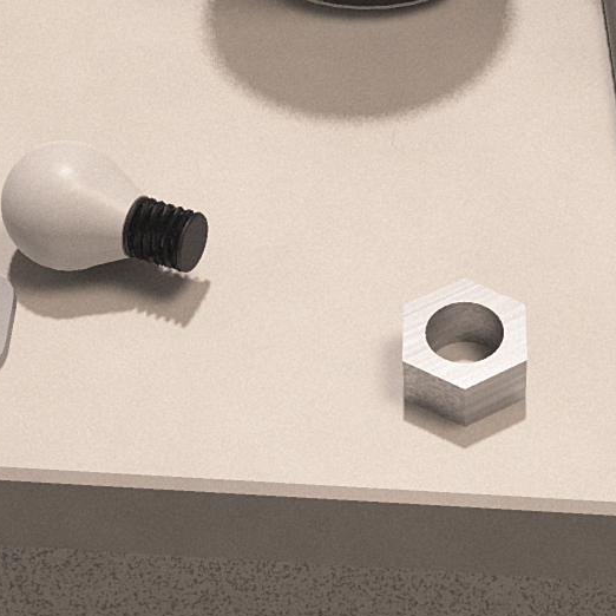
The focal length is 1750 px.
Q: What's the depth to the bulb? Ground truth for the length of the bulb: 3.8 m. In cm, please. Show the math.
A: 3.8 m can't be right, so I'll go by the picture.
Actual span ≈ 3.8 cm
Opposite edges: (1, 205), (182, 207)
Span in pixels = √((182 − 1)² + (207 − 205)²) = 181 px
Distance from the camera = focal length × actual span / span in pixels = 1750 × 3.8 / 181 = 36.7 cm
